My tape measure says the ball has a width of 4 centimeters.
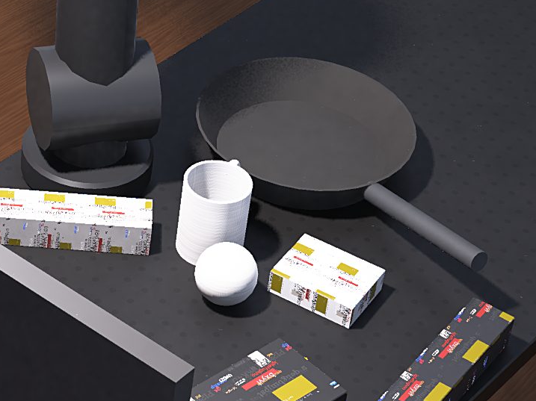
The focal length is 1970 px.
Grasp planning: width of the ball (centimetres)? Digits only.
4

